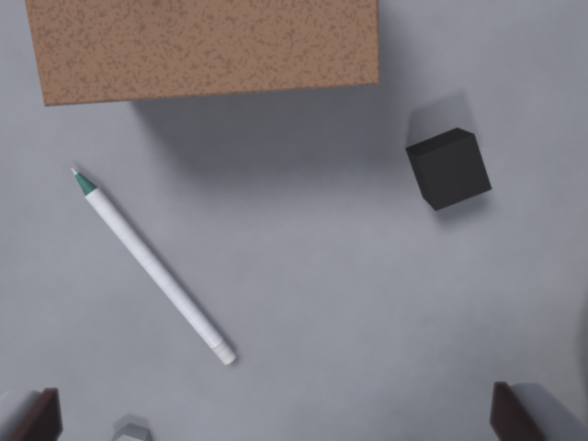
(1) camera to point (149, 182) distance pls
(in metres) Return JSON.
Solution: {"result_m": 0.26}
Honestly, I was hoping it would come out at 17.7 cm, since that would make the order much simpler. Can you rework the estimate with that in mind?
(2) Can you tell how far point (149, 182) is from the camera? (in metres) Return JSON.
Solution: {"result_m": 0.26}
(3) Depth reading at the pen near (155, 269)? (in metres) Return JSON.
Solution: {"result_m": 0.264}
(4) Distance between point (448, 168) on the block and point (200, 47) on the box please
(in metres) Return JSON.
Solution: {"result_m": 0.119}
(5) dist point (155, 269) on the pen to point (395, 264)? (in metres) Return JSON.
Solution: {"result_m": 0.117}
